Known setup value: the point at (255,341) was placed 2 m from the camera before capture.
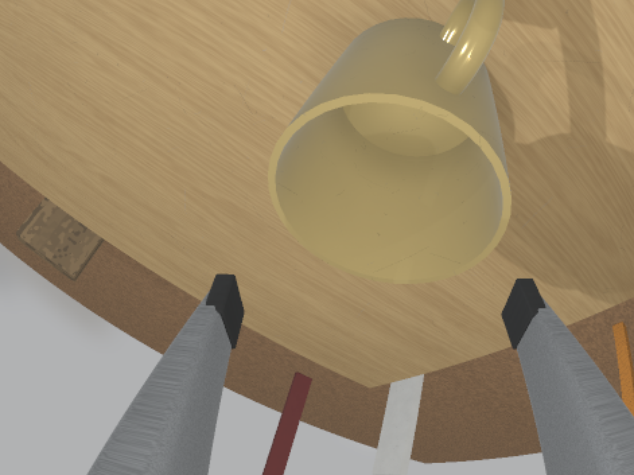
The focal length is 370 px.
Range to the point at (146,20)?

0.145 m

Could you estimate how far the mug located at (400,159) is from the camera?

0.159 m

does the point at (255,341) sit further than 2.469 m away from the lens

no

